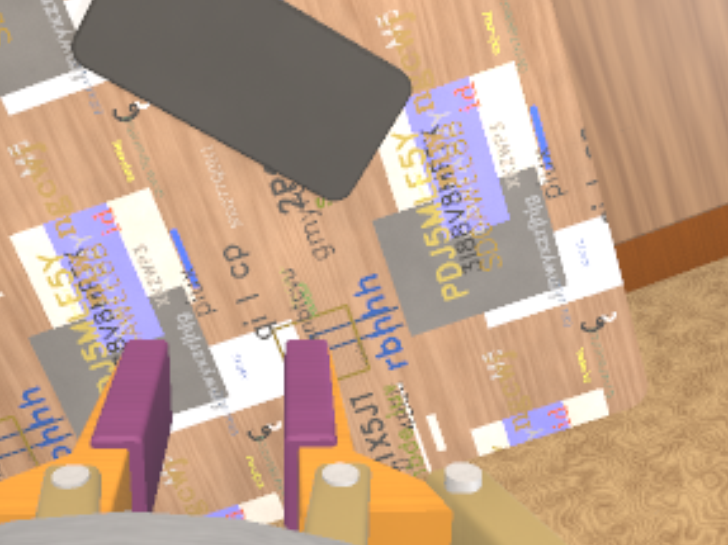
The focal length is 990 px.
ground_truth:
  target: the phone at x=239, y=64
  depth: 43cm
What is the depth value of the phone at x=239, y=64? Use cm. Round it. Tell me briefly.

Depth: 43cm.

